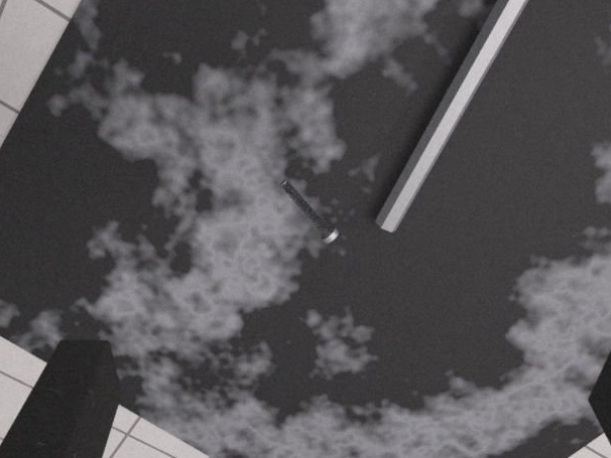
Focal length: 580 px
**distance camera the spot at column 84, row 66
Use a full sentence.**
The distance between the lens and the spot at column 84, row 66 is 16.3 centimeters.

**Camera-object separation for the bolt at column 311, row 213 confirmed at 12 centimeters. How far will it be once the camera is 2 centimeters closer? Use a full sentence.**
Going by the figure you gave, it's 10 centimeters.

